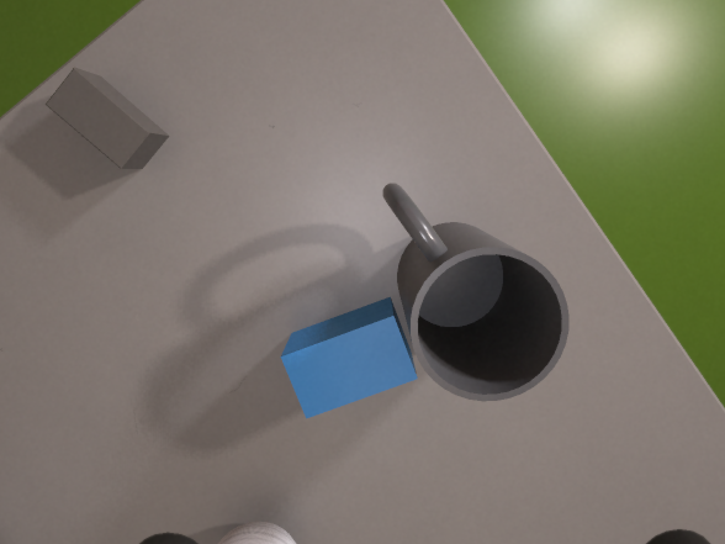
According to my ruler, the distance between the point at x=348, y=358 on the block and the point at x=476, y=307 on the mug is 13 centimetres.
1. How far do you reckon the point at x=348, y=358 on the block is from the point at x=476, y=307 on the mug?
13 centimetres.
